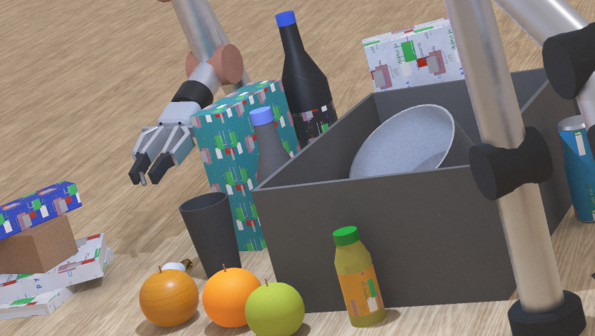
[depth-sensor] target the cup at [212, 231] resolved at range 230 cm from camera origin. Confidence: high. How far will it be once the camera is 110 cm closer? 120 cm
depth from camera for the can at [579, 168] Approximately 211 cm
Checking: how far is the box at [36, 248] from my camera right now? Approximately 245 cm
